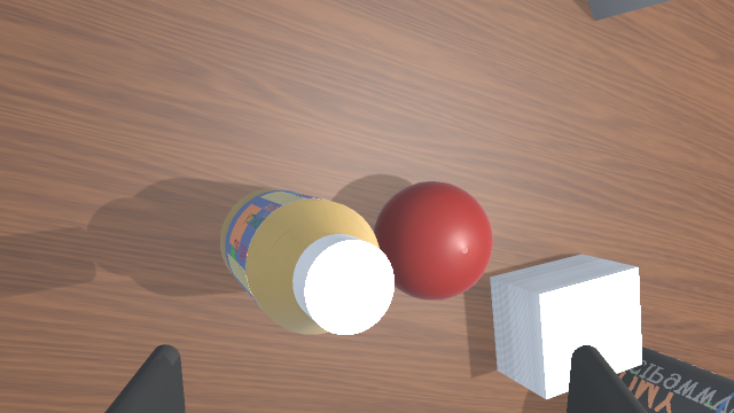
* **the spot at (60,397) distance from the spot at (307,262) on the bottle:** 143 mm.
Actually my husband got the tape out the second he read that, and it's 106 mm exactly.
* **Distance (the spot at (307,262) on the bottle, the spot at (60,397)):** 106 mm.
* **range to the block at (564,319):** 210 mm.
